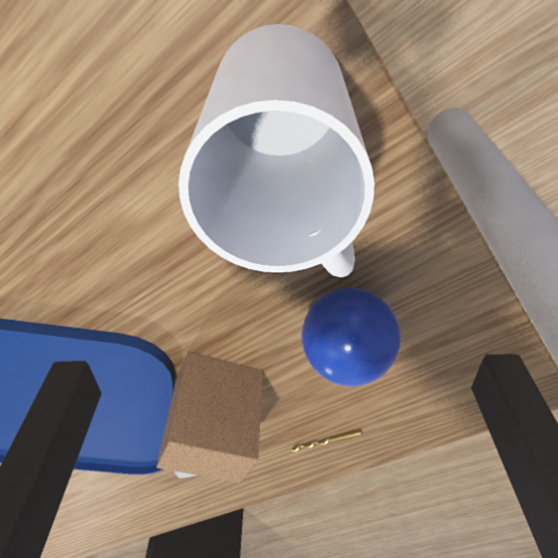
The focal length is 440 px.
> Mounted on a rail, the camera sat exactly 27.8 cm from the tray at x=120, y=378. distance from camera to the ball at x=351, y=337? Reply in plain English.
It's 19.3 cm away.
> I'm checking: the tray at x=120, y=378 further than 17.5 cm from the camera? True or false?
True.
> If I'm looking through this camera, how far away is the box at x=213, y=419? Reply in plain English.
23.7 cm.
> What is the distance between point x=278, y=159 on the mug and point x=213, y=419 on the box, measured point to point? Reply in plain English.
I get 14.4 cm.
